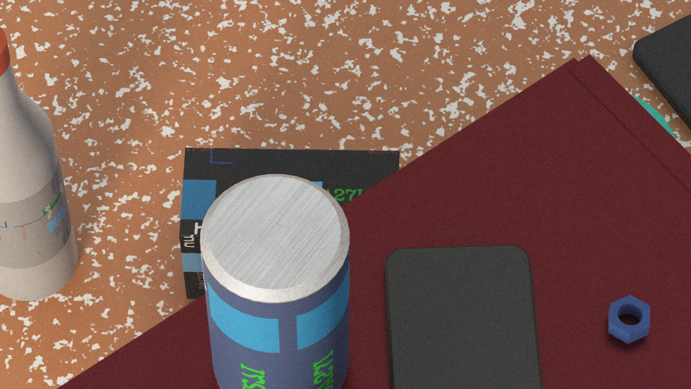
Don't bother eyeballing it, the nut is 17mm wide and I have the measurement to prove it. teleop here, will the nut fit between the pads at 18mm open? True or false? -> true
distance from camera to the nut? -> 896mm
